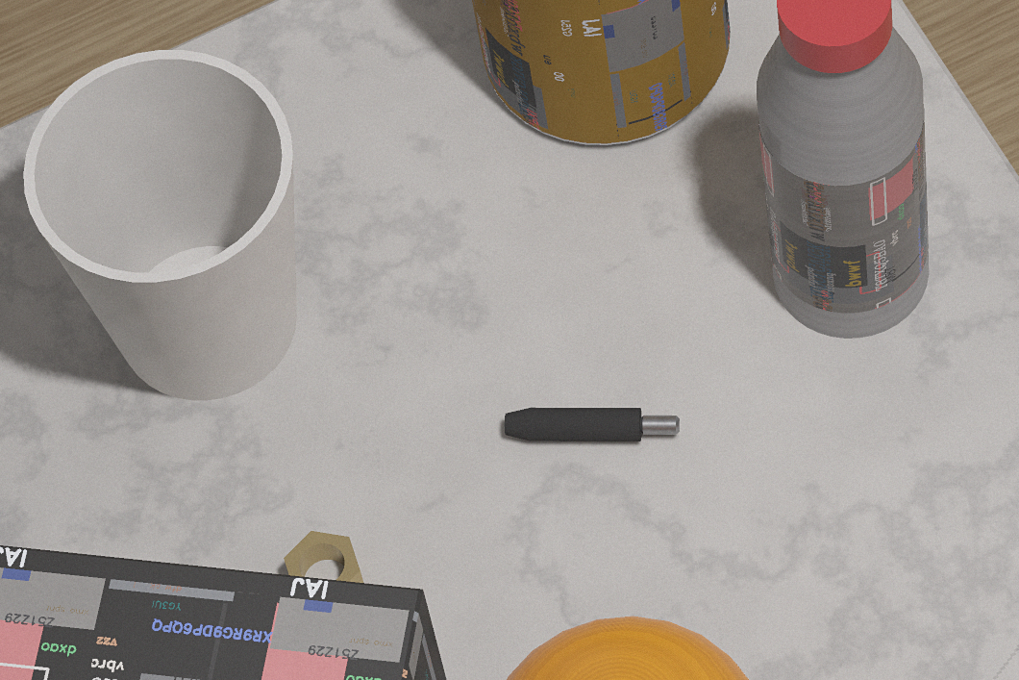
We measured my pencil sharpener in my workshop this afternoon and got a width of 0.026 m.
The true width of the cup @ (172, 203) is 0.07 m.
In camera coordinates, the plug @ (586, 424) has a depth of 1.28 m.
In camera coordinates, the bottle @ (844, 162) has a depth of 1.21 m.
